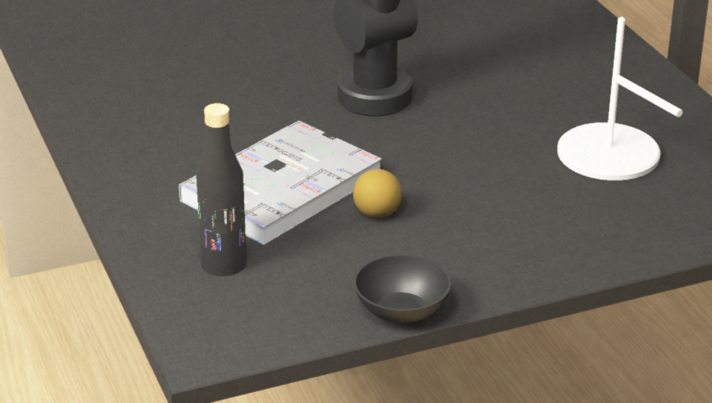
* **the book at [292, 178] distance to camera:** 2.32 meters.
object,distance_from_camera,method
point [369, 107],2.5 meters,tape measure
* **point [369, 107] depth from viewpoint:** 2.5 meters.
